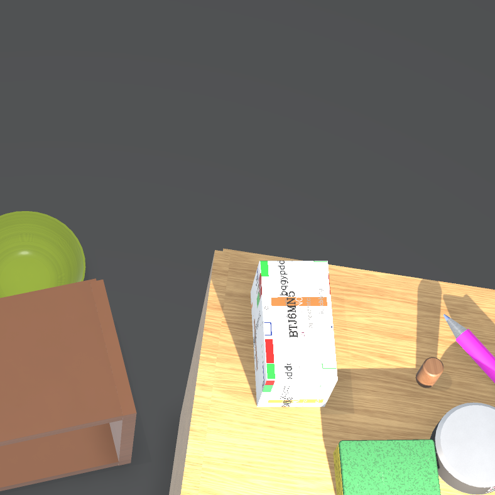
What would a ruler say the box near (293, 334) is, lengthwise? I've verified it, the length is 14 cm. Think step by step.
Actual span ~ 14.0 cm, as given
No estimate is needed, so the answer is 14.0 cm.
